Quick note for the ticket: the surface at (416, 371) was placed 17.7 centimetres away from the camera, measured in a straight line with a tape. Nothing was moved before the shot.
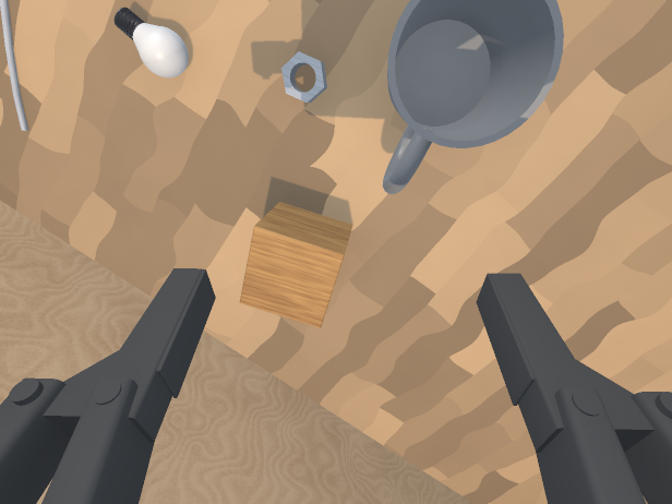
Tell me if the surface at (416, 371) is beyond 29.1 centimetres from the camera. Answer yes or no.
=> no
